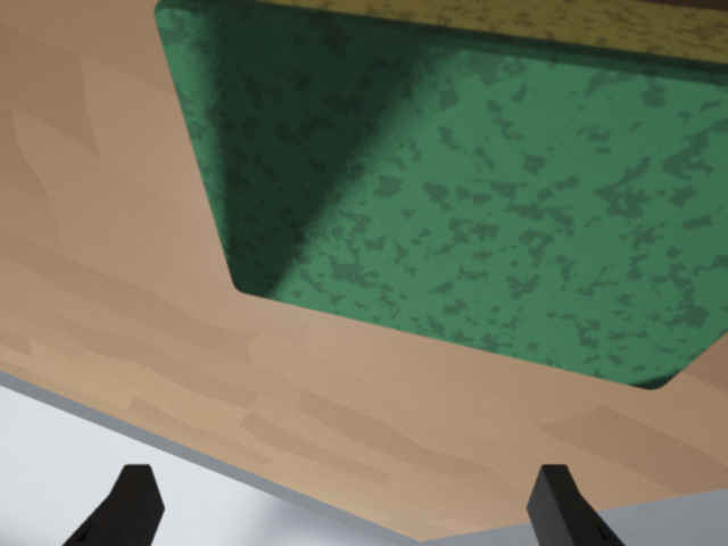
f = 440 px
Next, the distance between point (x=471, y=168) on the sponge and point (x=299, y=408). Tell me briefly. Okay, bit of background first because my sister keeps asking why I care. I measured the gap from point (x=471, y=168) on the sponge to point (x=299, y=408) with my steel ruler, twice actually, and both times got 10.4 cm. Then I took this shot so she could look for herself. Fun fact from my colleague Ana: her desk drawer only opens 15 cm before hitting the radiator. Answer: Straight line: 10.4 cm.
